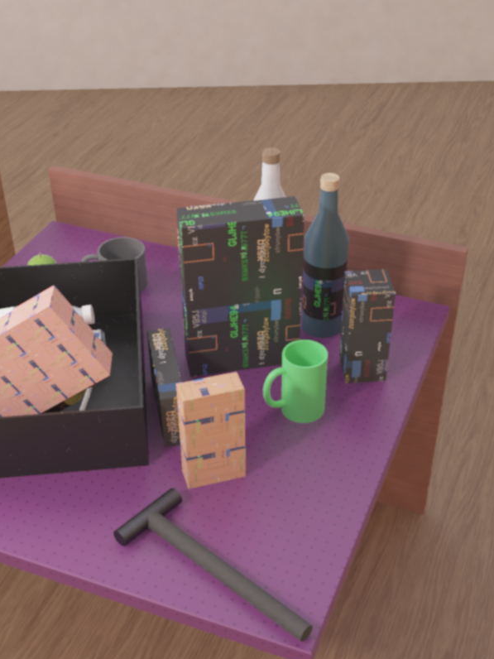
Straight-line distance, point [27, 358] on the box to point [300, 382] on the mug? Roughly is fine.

That's roughly 0.4 meters.

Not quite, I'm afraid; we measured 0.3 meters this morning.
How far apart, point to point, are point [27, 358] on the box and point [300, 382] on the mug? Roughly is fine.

It comes to 0.3 meters.

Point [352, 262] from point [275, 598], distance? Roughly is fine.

Straight line: 0.6 meters.

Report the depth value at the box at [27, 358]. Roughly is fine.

1 meter from the camera.

